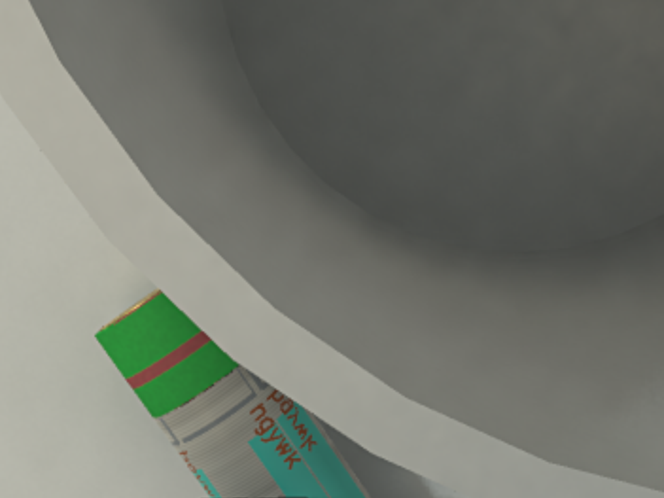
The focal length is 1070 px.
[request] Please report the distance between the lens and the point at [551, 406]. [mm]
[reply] I'd say 60 mm.
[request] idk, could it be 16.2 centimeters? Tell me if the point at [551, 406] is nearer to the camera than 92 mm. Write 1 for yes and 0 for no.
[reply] 1
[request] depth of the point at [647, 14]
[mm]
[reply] Looks like 145 mm.
